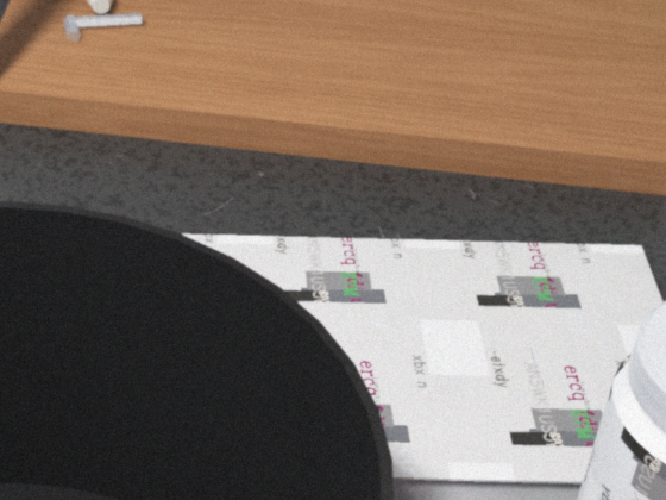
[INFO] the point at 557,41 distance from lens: 74.7 centimeters
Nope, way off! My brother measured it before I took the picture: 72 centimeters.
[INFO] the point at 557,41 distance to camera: 72 centimeters
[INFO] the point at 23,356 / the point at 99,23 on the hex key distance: 26.6 centimeters
